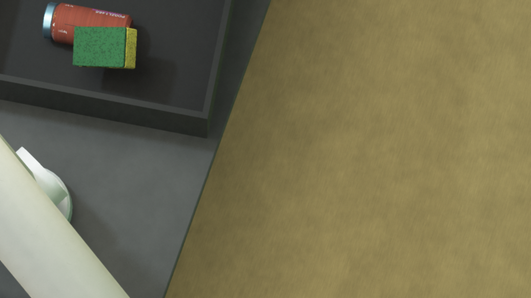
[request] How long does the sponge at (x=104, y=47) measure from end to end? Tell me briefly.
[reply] Approximately 0.3 ft.
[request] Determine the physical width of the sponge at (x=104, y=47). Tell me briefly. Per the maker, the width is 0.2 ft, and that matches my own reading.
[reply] No need to estimate: it's 0.2 ft.
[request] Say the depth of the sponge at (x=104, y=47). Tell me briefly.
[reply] The camera is 4.8 ft from the sponge at (x=104, y=47).
